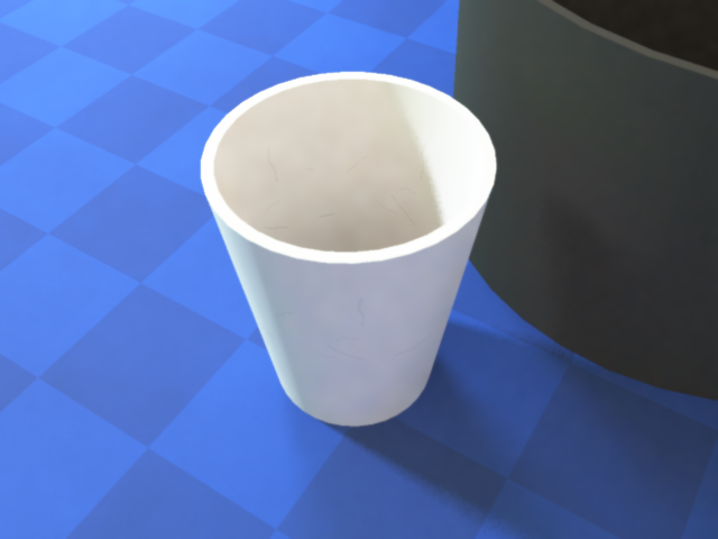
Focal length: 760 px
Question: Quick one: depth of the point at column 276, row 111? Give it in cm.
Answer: 21.7 centimeters

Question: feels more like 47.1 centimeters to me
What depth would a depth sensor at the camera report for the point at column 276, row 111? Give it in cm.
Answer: 21.7 centimeters

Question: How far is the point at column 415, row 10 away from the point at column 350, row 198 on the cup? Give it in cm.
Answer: 21 centimeters

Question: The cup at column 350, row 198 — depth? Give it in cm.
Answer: 24.5 centimeters

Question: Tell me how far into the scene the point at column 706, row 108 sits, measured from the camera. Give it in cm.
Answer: 17.6 centimeters

